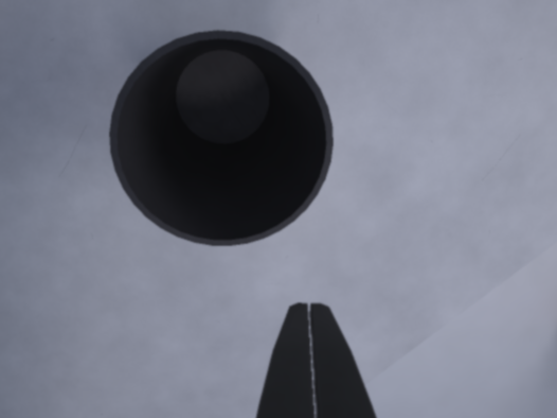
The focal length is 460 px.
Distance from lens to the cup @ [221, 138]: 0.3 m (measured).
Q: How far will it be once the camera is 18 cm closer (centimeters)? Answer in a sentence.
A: That would be 12 cm.
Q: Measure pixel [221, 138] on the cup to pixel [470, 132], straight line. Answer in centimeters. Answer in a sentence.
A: The Euclidean distance from pixel [221, 138] on the cup to pixel [470, 132] measures 17.4 cm.
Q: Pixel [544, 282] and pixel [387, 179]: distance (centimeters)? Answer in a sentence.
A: The Euclidean distance from pixel [544, 282] to pixel [387, 179] measures 123.7 cm.
